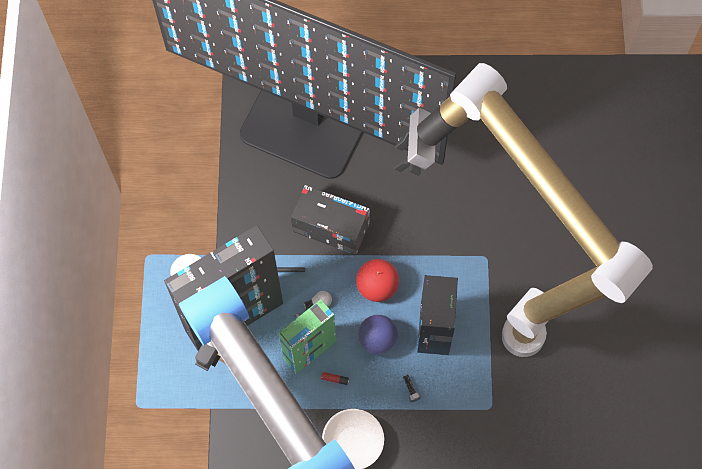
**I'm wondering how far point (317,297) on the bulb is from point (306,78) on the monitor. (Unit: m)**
0.4

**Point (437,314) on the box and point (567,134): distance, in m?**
0.5

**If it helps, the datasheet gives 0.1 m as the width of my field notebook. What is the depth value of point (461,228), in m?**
2.6

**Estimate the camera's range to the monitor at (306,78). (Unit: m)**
2.5

